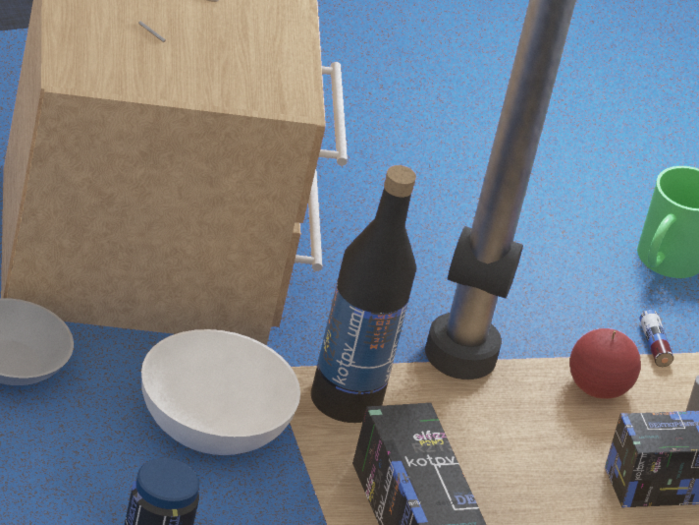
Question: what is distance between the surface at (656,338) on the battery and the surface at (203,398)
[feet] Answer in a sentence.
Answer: The surface at (656,338) on the battery and the surface at (203,398) are 1.7 feet apart.

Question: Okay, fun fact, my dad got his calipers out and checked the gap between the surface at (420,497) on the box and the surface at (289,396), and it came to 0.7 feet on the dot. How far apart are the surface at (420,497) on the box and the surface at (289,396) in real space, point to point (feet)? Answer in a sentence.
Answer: The straight-line distance between the surface at (420,497) on the box and the surface at (289,396) is 0.7 feet.

